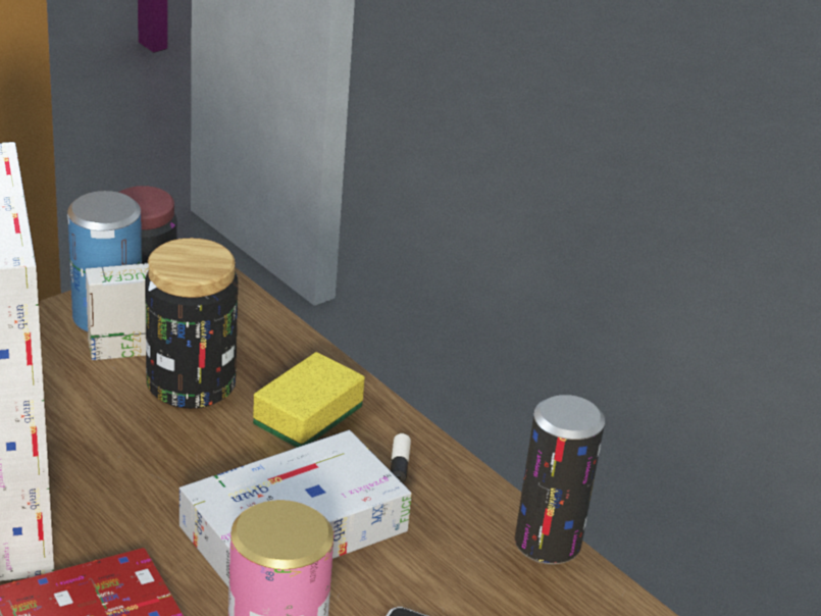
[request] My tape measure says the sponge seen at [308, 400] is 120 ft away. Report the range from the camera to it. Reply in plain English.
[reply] Roughly 4.9 ft. The 120 ft figure must have the wrong number or unit.
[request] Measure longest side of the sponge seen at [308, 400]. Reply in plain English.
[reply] Roughly 0.3 ft at its longest.
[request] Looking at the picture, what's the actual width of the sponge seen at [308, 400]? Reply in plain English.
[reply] About 0.2 ft across.
